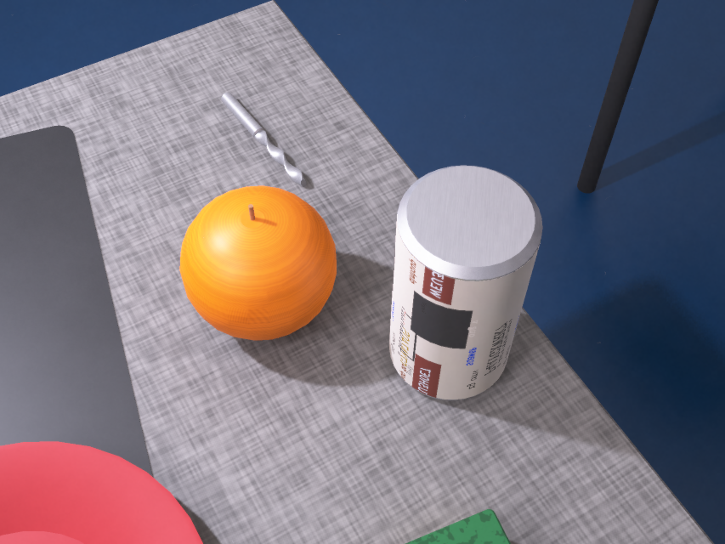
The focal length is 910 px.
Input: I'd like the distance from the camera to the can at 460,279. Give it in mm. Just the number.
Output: 392
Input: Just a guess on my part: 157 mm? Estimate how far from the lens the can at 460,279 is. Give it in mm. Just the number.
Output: 392
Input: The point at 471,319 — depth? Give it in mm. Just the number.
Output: 417
